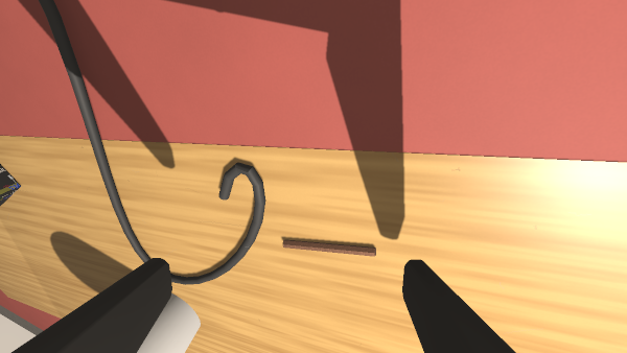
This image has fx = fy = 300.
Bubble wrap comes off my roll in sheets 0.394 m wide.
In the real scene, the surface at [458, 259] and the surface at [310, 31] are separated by 0.102 m, point to point.
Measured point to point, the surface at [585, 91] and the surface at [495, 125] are 0.021 m apart.
